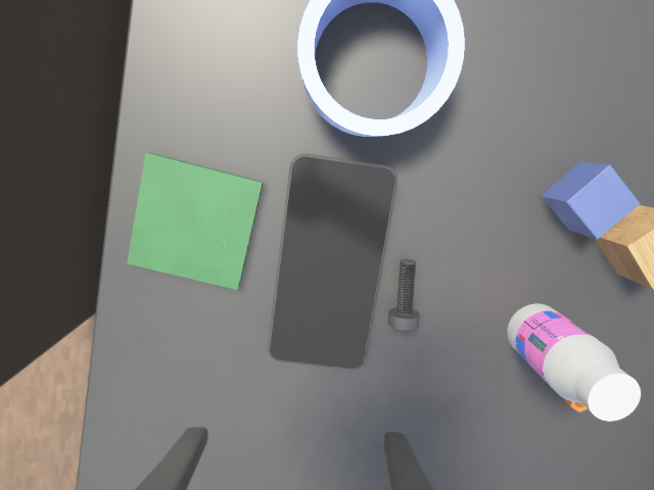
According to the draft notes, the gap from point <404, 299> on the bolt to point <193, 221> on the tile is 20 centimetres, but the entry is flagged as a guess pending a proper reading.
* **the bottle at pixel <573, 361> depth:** 27 centimetres
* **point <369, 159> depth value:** 31 centimetres
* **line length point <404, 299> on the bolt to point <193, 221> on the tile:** 16 centimetres
